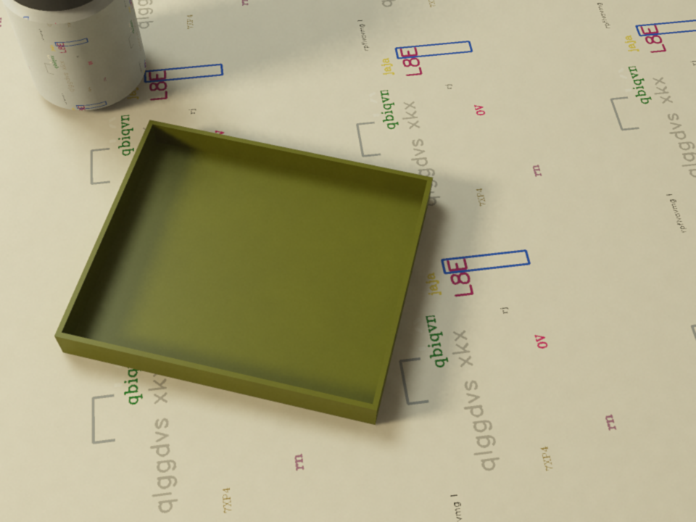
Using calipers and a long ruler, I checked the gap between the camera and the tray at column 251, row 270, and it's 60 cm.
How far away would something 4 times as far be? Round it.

240 cm

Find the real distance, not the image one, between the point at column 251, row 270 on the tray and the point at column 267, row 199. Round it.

~5 cm

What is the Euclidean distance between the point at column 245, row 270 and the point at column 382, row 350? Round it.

~10 cm

